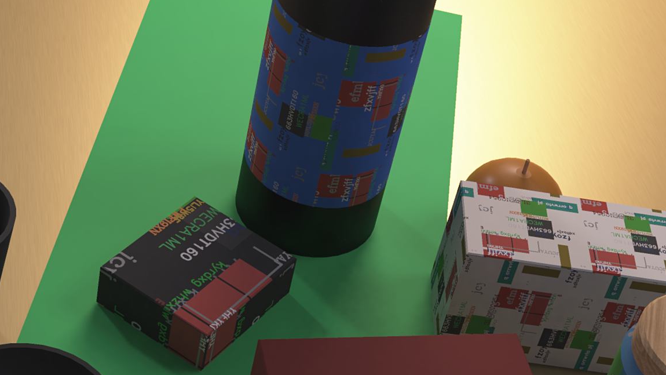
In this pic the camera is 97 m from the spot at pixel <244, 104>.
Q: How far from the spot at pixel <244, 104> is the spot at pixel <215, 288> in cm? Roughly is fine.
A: 21 cm
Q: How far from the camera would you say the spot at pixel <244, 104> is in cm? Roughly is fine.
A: That 97 m doesn't fit this picture. I'd estimate 97 cm.
